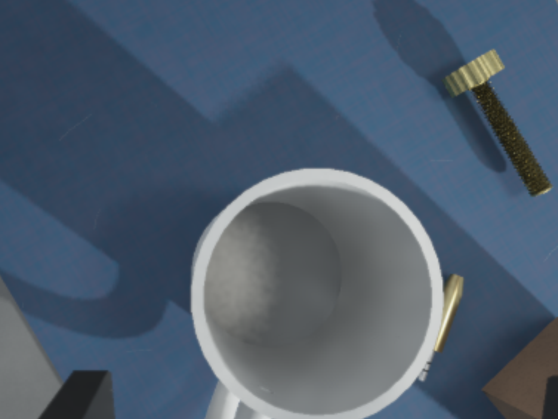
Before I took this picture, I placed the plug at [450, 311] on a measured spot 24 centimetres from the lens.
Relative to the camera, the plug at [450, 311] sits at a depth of 24 centimetres.
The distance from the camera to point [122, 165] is 23.1 centimetres.
